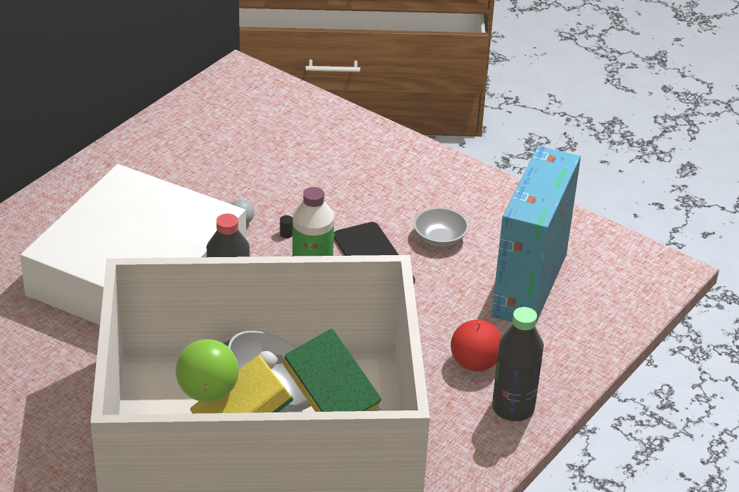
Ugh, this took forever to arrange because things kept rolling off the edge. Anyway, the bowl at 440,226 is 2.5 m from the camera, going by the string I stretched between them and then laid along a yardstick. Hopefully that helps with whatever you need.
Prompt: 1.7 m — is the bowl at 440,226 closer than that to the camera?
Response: no

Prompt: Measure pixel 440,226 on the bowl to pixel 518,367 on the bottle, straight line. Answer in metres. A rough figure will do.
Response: Straight line: 0.4 m.

